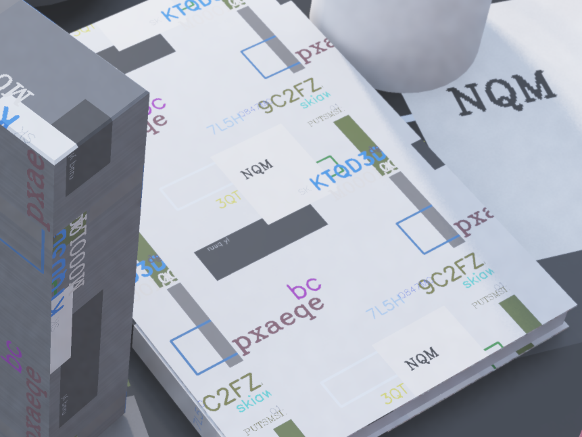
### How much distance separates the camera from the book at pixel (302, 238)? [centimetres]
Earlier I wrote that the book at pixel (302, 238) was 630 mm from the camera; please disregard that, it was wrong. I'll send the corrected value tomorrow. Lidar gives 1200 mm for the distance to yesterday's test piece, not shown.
74.1 cm

